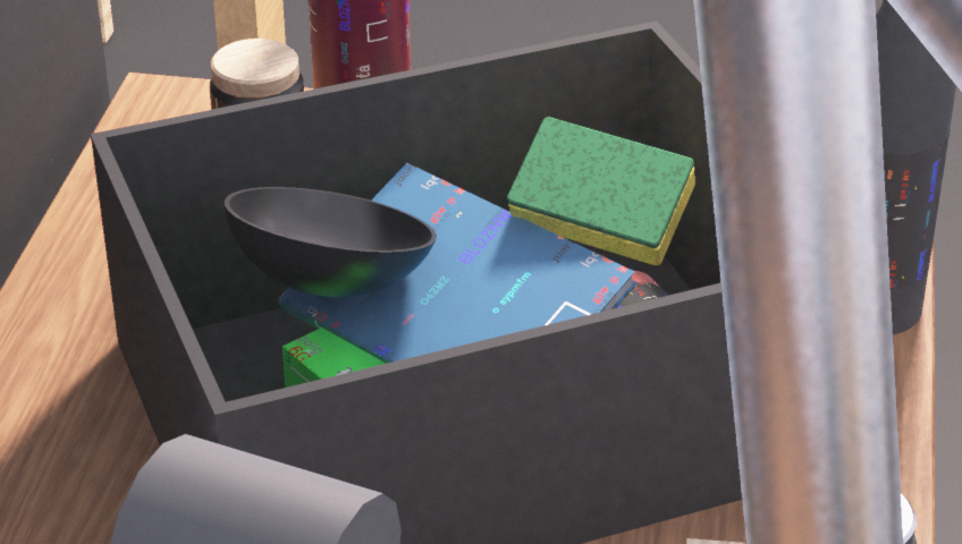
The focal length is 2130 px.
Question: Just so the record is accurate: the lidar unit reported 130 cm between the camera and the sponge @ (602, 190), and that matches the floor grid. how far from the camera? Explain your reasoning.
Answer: Distance ≈ 130.0 cm (as stated)
Answer: 130.0 cm
